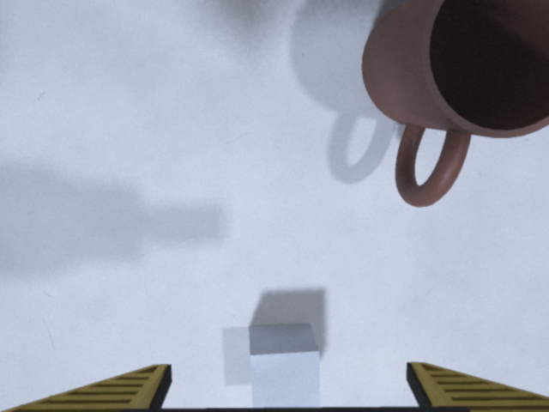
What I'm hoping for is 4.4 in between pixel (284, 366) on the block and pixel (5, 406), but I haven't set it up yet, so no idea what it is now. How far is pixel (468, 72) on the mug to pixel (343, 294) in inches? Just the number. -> 5.6
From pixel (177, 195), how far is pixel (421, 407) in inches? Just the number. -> 8.5
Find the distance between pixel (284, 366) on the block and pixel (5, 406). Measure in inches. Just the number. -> 6.6
